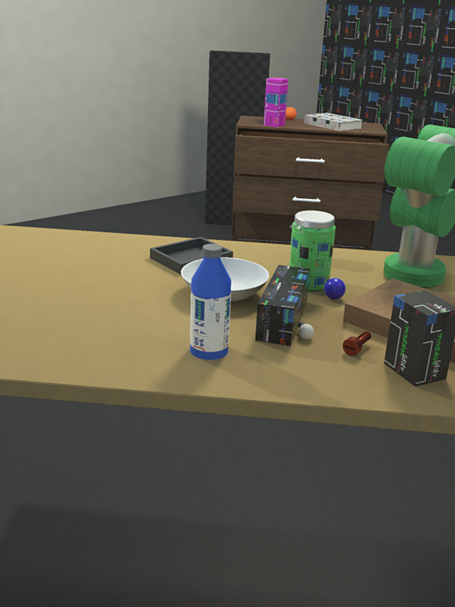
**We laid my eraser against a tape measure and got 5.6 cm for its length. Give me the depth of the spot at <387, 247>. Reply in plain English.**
In camera coordinates, the spot at <387, 247> has a depth of 401.6 cm.

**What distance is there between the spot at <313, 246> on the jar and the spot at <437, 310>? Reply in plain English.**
The segment joining the spot at <313, 246> on the jar and the spot at <437, 310> has a length of 36.8 cm.

